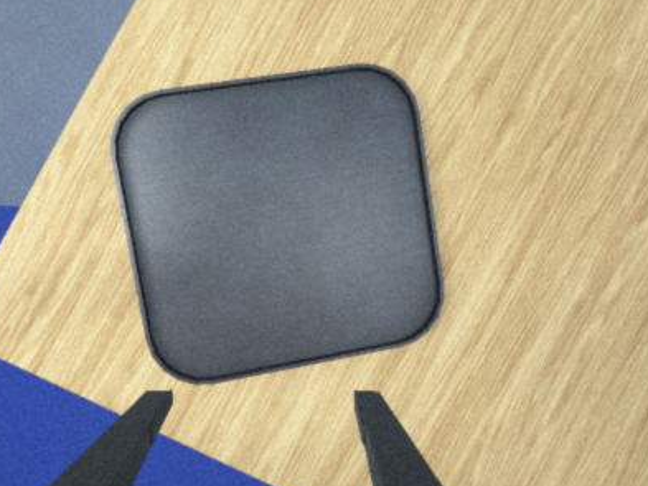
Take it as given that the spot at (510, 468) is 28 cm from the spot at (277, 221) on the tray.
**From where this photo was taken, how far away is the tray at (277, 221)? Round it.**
31 cm

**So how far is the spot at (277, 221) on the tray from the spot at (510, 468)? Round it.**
28 cm

